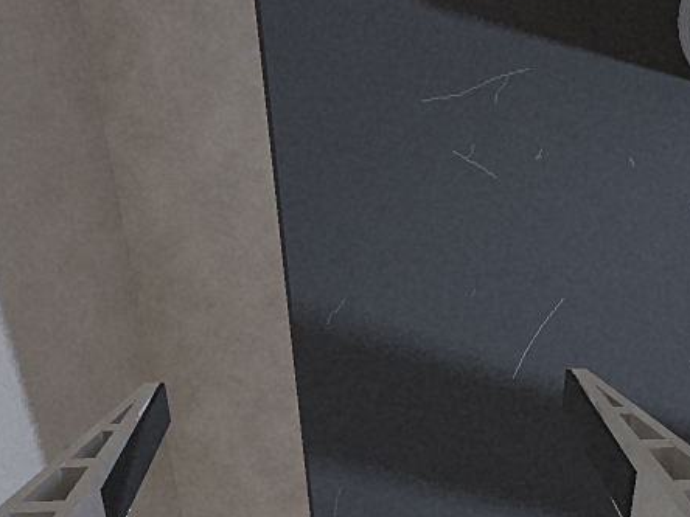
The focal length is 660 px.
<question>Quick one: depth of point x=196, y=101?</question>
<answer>~95.5 centimeters</answer>
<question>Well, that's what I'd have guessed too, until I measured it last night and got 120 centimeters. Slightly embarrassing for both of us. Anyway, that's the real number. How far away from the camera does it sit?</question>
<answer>120 centimeters</answer>
